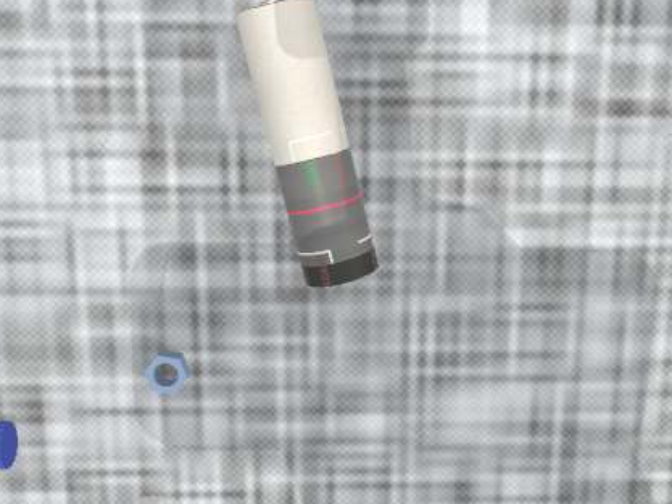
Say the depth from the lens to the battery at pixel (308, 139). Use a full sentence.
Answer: The battery at pixel (308, 139) is at a depth of 186 millimetres.
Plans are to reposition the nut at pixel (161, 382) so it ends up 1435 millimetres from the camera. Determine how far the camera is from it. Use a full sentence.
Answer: Seen from the camera, the nut at pixel (161, 382) lies at a depth of 214 millimetres.
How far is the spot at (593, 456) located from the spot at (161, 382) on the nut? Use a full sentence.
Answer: A string stretched from the spot at (161, 382) on the nut to the spot at (593, 456) would measure 116 millimetres.
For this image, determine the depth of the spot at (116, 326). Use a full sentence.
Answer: The distance between the lens and the spot at (116, 326) is 214 millimetres.
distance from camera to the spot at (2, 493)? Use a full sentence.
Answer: The camera is separated from the spot at (2, 493) by 224 millimetres.
